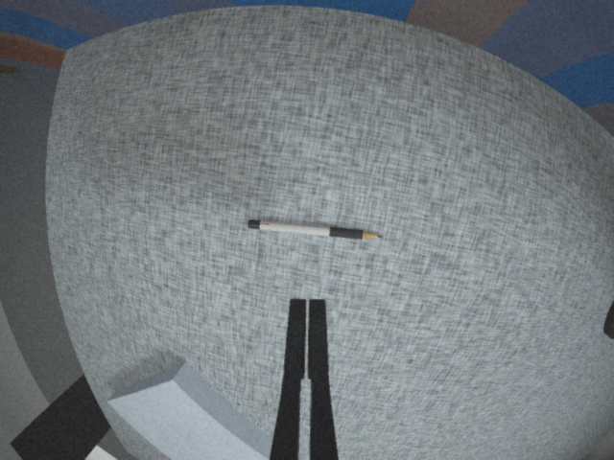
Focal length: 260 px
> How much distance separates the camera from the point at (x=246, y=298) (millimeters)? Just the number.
224
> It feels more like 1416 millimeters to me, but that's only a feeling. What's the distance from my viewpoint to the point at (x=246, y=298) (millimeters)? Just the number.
224
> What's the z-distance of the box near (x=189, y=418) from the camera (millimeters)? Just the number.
237
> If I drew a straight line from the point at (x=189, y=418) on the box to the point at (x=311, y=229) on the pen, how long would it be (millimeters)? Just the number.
283
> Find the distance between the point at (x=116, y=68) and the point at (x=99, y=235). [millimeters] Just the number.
194
